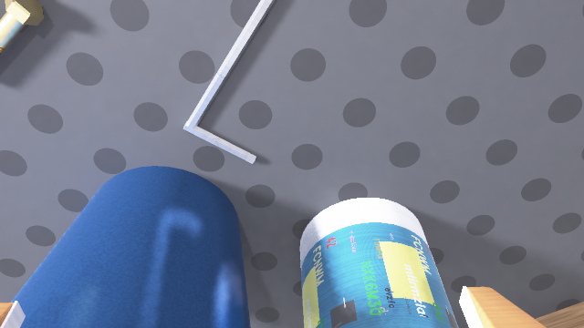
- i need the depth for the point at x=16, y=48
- 15.5 cm
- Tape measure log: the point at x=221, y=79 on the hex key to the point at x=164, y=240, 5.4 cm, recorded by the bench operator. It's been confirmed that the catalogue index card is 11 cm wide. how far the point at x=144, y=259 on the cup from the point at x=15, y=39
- 8.2 cm
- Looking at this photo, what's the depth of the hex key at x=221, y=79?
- 15.7 cm
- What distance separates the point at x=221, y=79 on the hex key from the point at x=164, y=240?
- 5.4 cm
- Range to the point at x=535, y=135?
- 17.6 cm
